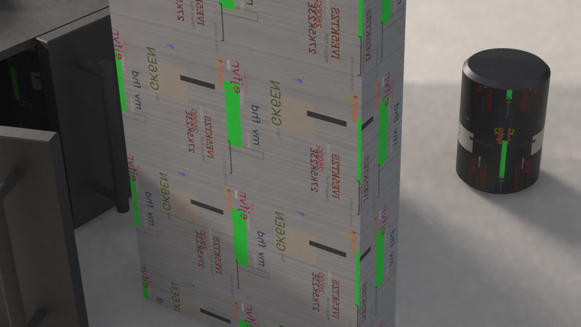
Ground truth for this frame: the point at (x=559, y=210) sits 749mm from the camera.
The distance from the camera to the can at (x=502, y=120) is 734mm.
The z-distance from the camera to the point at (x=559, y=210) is 749mm.
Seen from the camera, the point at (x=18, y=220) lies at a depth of 595mm.
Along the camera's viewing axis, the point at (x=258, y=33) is 526mm out.
